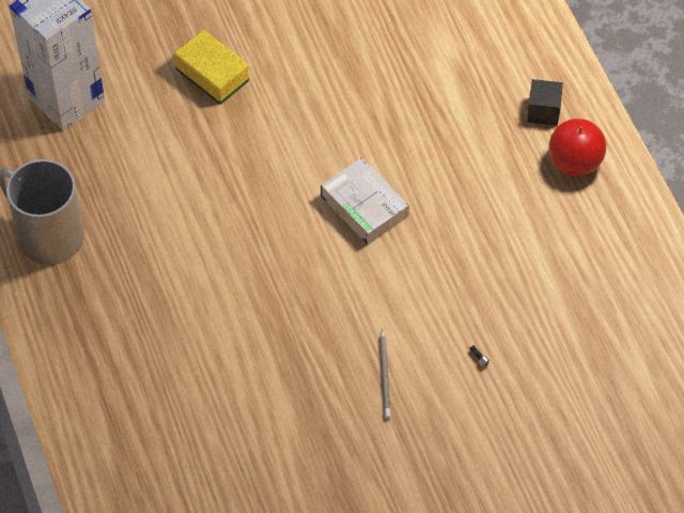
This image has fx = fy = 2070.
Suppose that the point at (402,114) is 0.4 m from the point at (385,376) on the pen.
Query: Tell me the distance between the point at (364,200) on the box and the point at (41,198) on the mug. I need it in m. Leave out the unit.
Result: 0.4
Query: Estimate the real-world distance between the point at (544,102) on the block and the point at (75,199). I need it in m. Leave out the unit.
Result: 0.6
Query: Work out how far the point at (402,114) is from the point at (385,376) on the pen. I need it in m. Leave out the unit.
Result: 0.4
